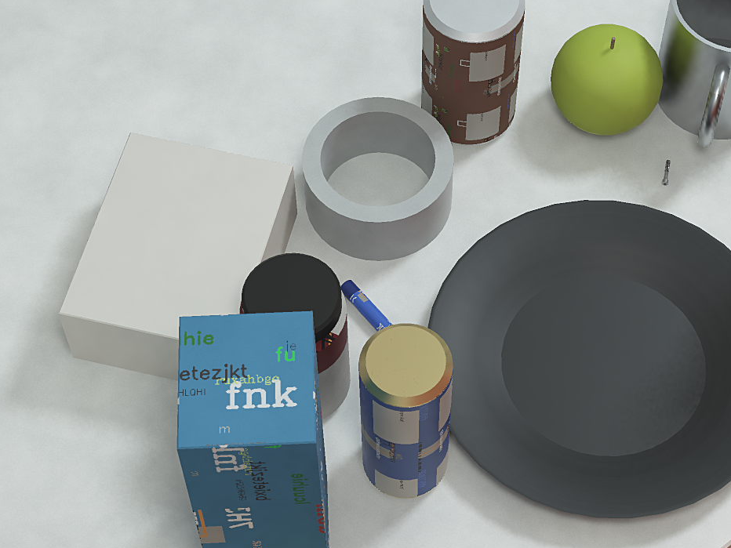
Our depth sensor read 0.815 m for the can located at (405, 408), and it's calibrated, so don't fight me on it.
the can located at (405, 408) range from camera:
0.815 m
